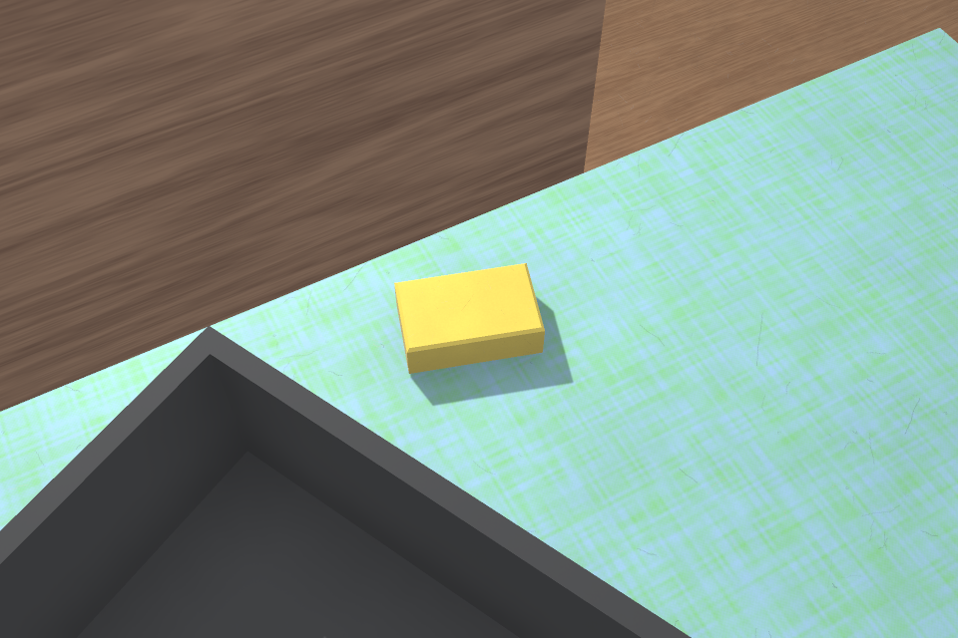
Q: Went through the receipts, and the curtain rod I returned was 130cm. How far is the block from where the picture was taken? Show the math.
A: Actual size ≈ 5.7 cm
Endpoints: (401, 328), (537, 306)
Size in the image = √((537 − 401)² + (328 − 306)²) = 138 px
Focal length ≈ 1050 px
Distance from the camera = focal length × actual size / size in the image = 1050 × 5.7 / 138 = 43.4 cm
